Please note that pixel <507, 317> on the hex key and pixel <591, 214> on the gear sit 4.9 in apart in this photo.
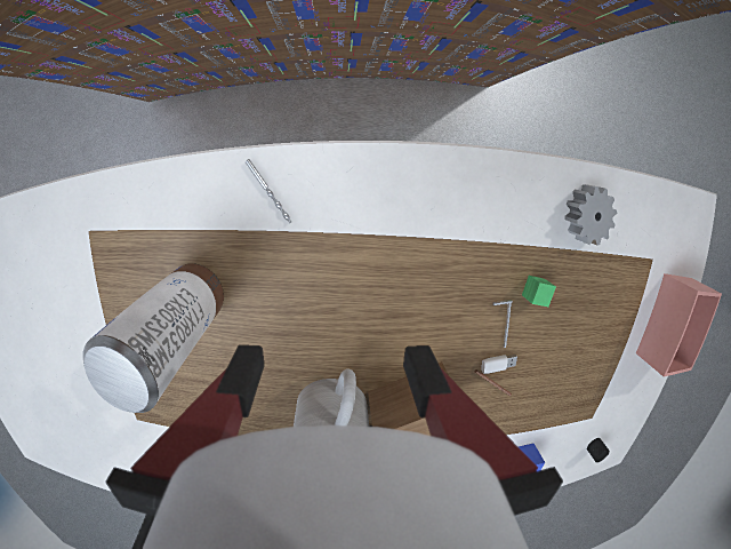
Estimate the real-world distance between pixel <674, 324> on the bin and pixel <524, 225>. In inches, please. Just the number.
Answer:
10.2
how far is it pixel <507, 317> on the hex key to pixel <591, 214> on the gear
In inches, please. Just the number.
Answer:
4.9
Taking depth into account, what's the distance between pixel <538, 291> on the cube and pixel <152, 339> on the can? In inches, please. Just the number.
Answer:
11.6
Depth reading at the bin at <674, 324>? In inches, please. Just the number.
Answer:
11
